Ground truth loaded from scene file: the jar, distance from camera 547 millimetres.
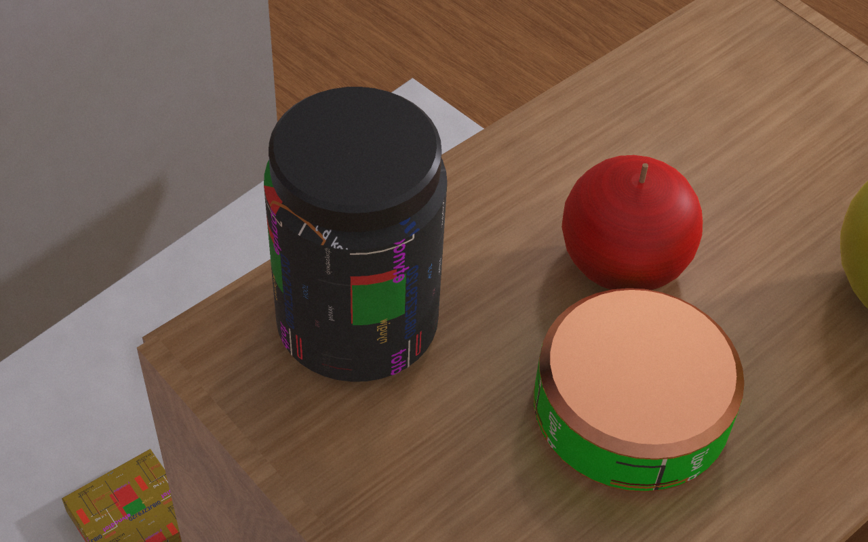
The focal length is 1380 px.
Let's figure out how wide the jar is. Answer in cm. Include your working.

Distance = 54.7 cm (given)
Endpoints: (268, 234), (443, 234)
Size in the image = 443 − 268 = 175 px
True size = distance × size in the image / focal length = 54.7 × 175 / 1380 = 6.9 cm
